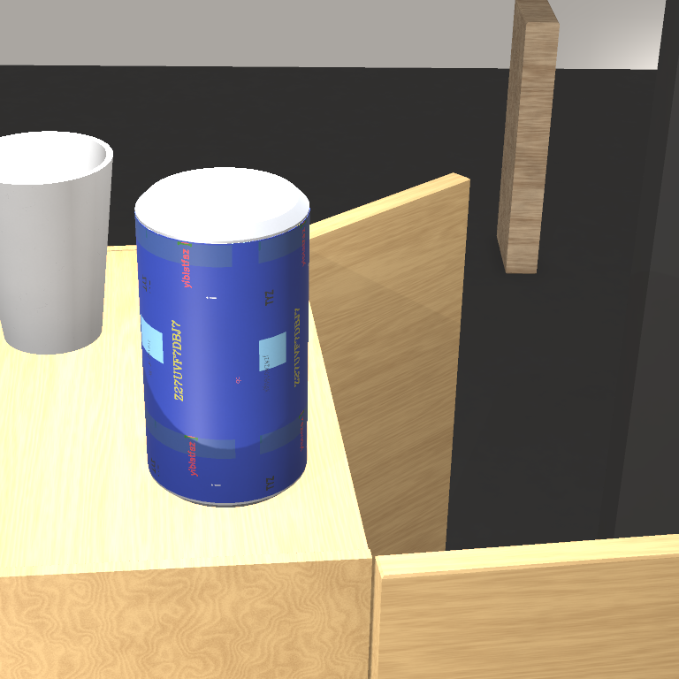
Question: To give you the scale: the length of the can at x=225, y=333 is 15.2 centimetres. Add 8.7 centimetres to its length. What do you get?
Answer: 23.9 centimetres

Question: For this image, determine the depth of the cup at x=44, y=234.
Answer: ~74 centimetres

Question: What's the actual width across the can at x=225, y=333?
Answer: ~7.3 centimetres

